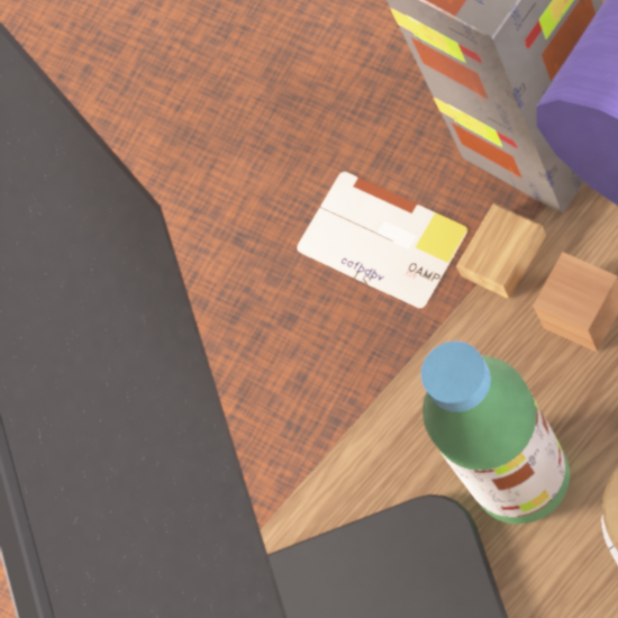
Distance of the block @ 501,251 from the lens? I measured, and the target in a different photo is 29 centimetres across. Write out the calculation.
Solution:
Physical size ≈ 3.4 cm
Edges: (475, 235), (527, 265)
Size in the image = √((527 - 475)² + (265 - 235)²) = 60 px
Focal length ≈ 1930 px
Distance = focal length · physical size / size in the image = 1930 · 3.4 / 60 = 109.4 cm
